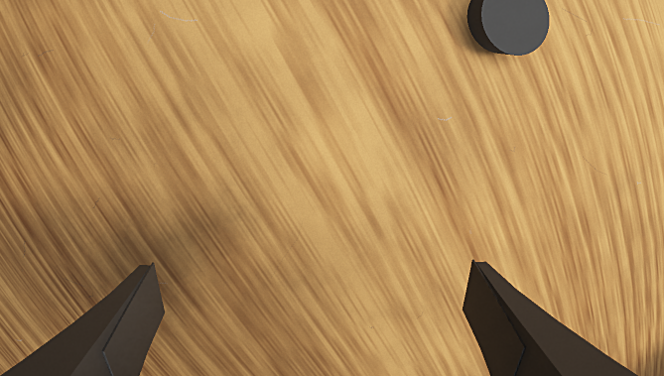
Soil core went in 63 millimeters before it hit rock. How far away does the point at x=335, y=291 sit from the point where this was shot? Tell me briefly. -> Roughly 250 millimeters from the viewpoint.
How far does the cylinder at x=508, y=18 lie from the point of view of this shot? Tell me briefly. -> Close to 182 millimeters.
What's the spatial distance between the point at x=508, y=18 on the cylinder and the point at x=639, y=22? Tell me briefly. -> Roughly 105 millimeters in a straight line.
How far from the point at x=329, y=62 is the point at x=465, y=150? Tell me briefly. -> Approximately 86 millimeters.
